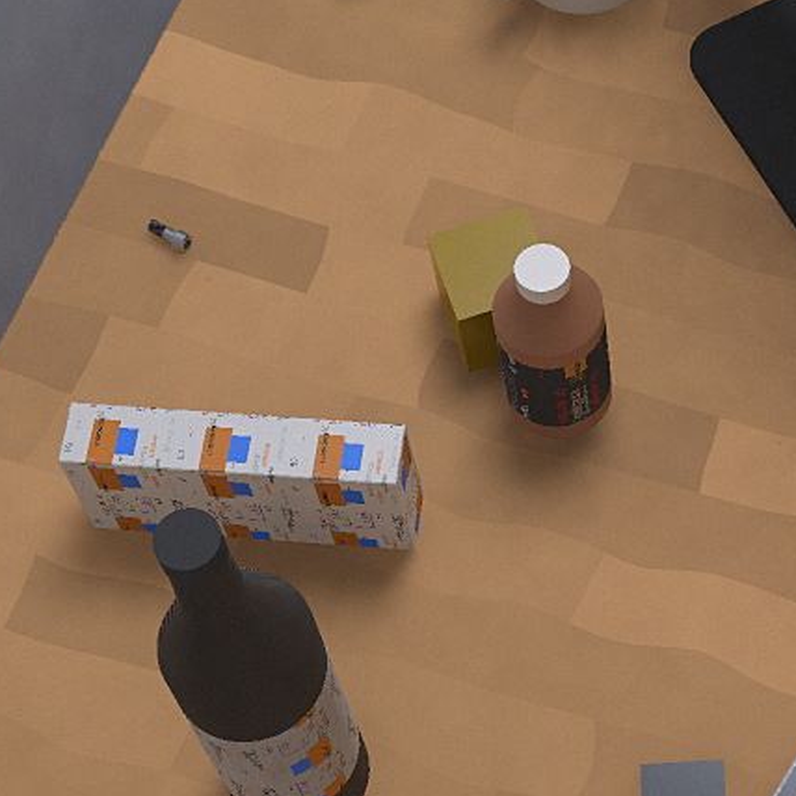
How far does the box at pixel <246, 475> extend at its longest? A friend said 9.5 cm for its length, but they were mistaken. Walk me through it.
Depth ≈ 133.3 cm
Endpoints: (60, 463), (422, 488)
Span in pixels = √((422 − 60)² + (488 − 463)²) = 363 px
Focal length ≈ 2420 px
True span = depth × span in pixels / focal length = 133.3 × 363 / 2420 = 20.0 cm
